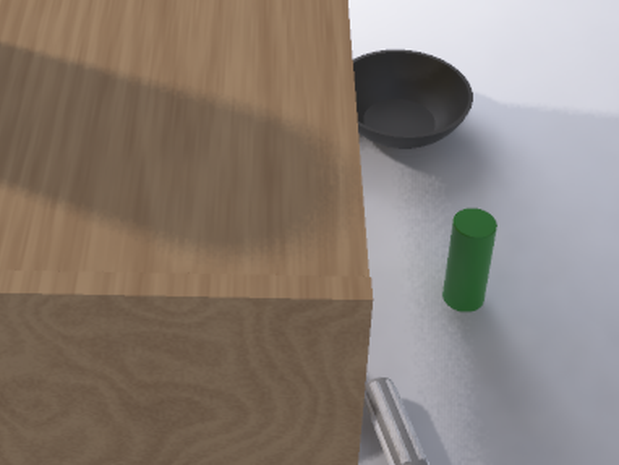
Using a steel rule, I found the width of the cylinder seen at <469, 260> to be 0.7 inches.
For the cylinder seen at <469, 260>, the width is 0.7 inches.
